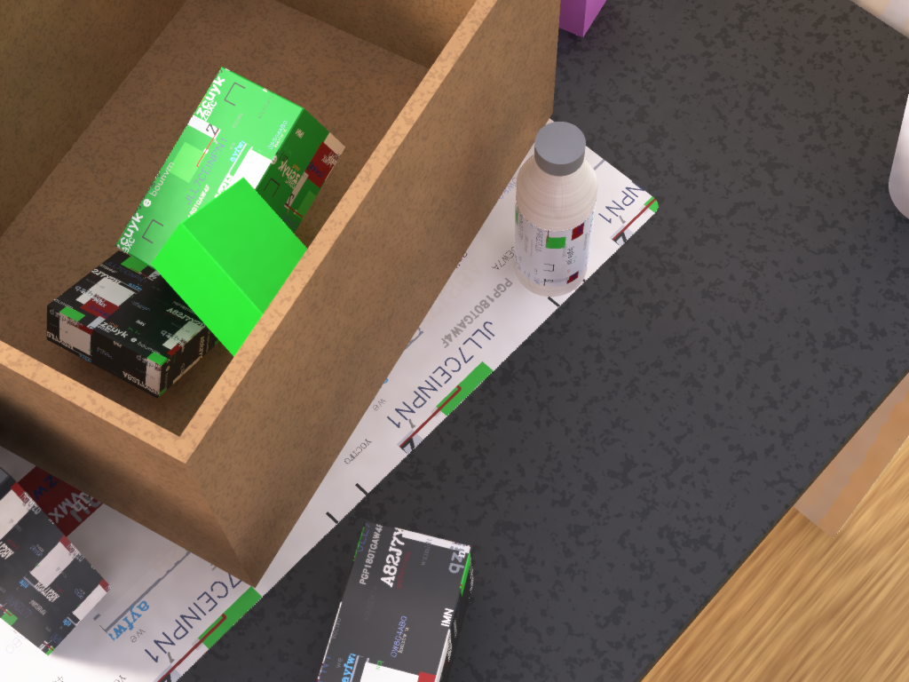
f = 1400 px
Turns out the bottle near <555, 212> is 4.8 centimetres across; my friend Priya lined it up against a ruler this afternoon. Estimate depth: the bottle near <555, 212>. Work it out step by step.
Actual size = 4.8 cm (given)
Opposite edges: (516, 207), (594, 210)
Size in the image = √((594 - 516)² + (210 - 207)²) = 78 px
Distance = focal length × actual size / size in the image = 1400 × 4.8 / 78 = 86.2 cm
